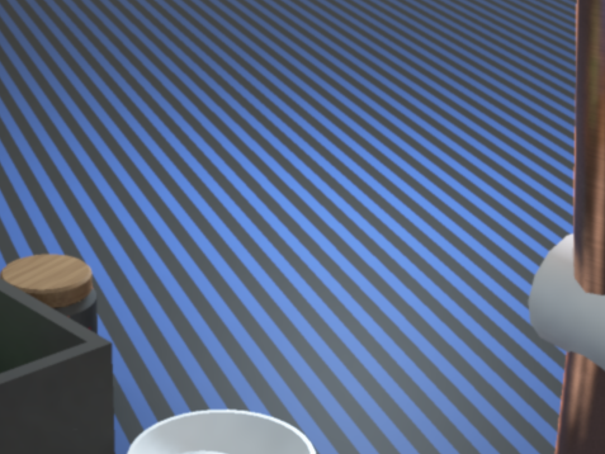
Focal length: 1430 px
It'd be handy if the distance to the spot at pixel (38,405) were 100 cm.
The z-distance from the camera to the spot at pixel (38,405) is 83.1 cm.
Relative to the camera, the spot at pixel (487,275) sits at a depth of 137.6 cm.
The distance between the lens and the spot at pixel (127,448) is 106.8 cm.
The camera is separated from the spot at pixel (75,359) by 84.1 cm.
